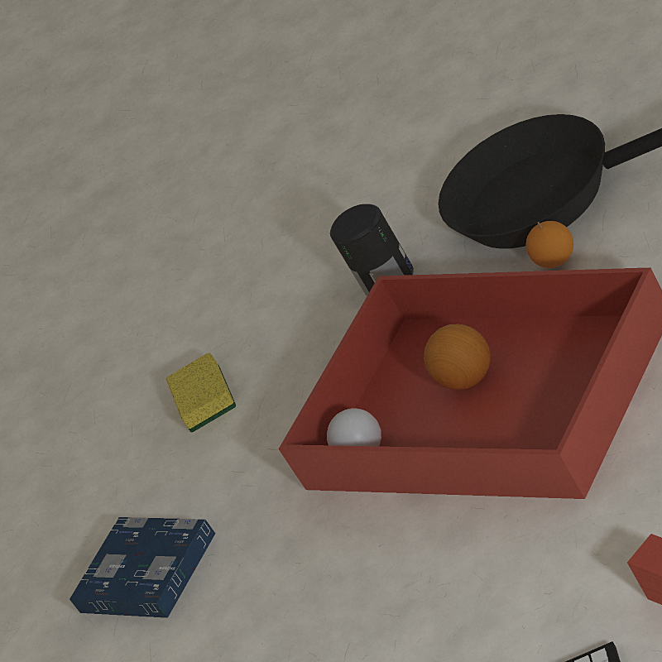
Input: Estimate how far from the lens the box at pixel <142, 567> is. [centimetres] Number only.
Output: 286
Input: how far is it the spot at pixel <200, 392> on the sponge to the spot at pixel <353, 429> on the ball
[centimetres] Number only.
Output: 33
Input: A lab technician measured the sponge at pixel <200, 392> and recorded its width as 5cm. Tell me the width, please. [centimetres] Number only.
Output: 5
